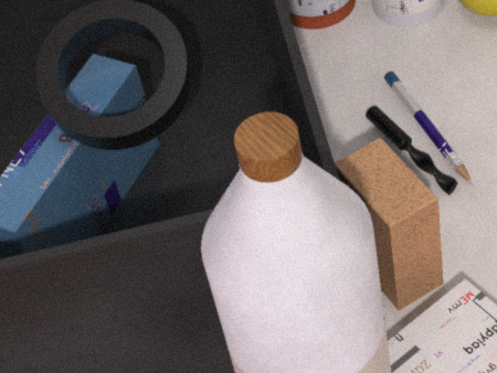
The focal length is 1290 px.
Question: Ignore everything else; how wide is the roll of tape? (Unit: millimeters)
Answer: around 106 mm

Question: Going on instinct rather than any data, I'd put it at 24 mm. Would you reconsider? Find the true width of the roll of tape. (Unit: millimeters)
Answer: around 106 mm

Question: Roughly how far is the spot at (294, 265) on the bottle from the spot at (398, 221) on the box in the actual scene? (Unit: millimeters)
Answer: around 216 mm

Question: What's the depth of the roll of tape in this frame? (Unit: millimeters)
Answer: around 924 mm

